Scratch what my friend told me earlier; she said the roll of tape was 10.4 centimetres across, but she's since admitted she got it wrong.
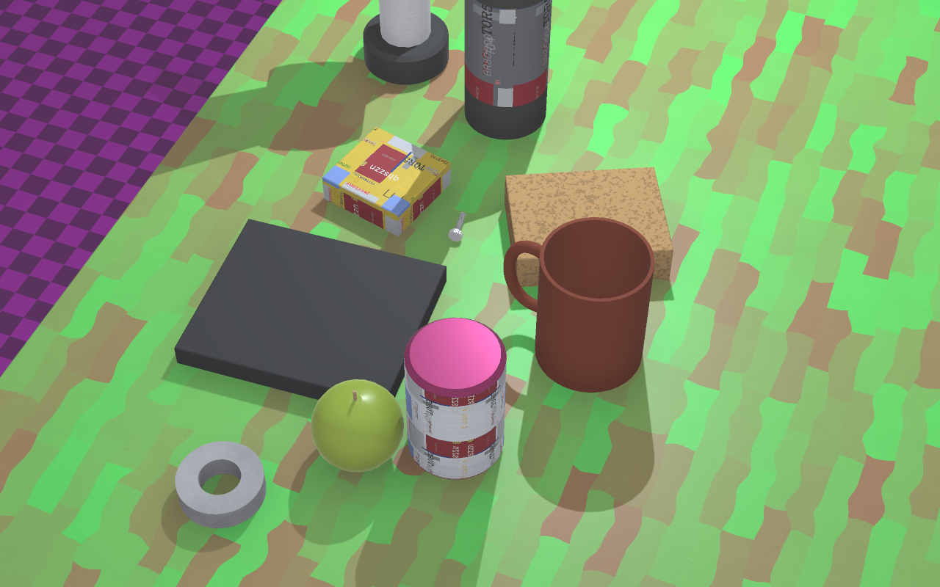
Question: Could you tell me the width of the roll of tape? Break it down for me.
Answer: Distance from the camera ≈ 116.1 cm
Edge pixels: (177, 495), (263, 474)
Size in the image = sqrt((263 - 177)^2 + (495 - 474)^2) = 89 px
Focal length ≈ 1570 px
Real size = distance from the camera * size in the image / focal length = 116.1 * 89 / 1570 = 6.6 cm
